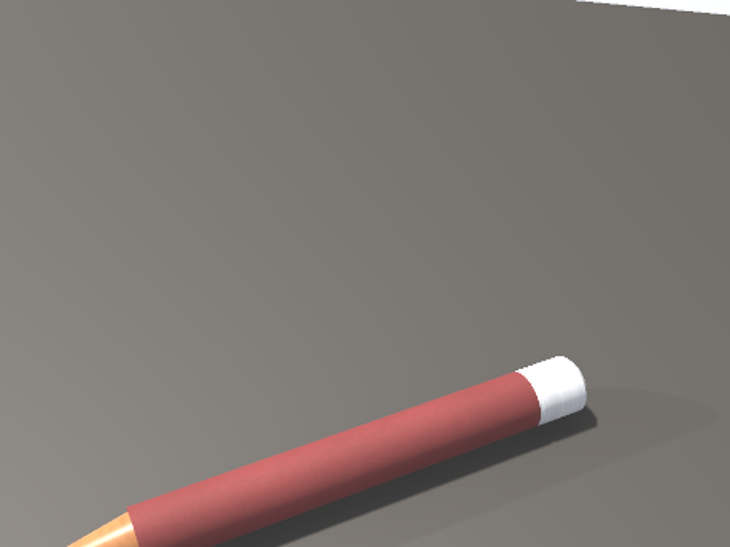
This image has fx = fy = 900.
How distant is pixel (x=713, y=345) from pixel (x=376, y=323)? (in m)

Close to 0.08 m.

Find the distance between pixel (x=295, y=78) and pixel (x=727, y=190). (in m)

That's roughly 0.14 m.

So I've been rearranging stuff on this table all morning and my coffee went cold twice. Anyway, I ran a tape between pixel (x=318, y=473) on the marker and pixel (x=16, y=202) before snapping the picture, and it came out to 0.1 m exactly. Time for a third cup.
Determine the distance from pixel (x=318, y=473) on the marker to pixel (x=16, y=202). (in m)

0.1 m

